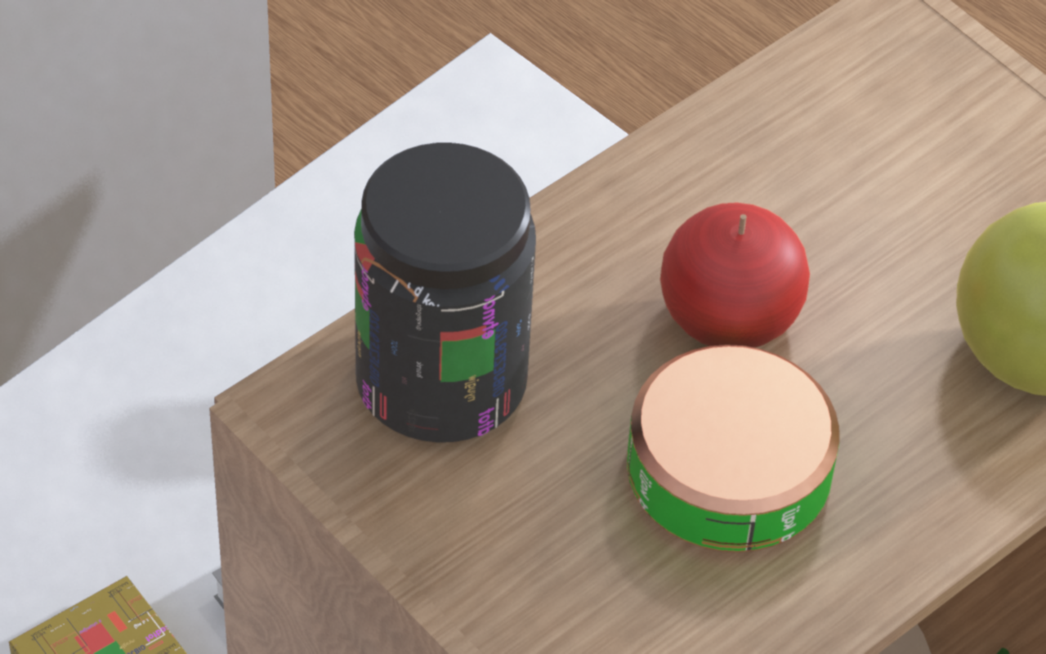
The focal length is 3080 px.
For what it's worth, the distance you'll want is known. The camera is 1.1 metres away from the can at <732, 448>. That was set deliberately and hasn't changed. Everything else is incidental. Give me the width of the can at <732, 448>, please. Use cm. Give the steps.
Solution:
Depth = 110.0 cm (from the question)
Endpoints: (630, 428), (833, 468)
Size in the image = sqrt((833 - 630)**2 + (468 - 428)**2) = 207 px
True size = depth * size in the image / focal length = 110.0 * 207 / 3080 = 7.4 cm
